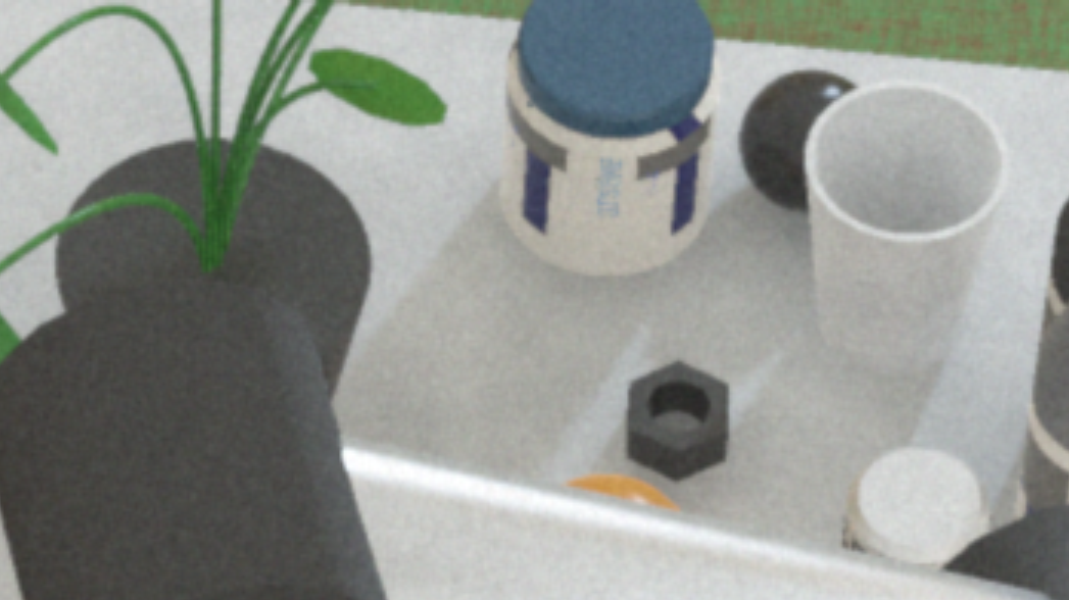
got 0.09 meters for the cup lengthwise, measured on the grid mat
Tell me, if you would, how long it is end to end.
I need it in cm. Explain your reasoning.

Actual span ≈ 9.0 cm (from the question)
Answer: 9.0 cm
